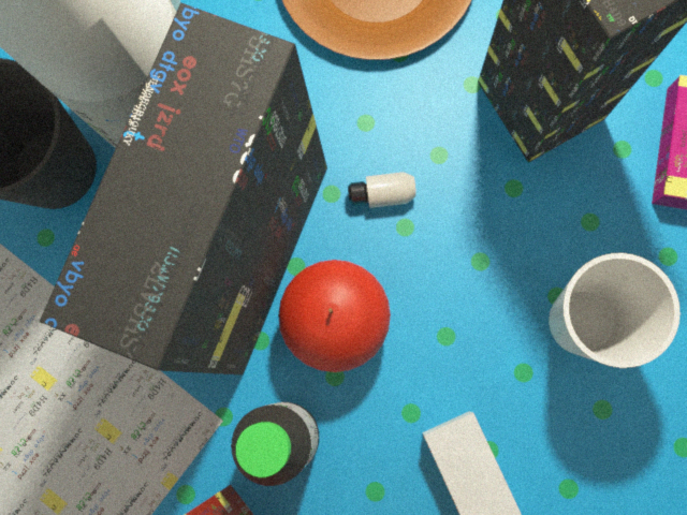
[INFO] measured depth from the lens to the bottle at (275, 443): 47.1 centimeters
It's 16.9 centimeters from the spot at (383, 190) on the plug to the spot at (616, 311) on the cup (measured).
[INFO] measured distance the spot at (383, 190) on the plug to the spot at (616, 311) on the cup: 16.9 centimeters
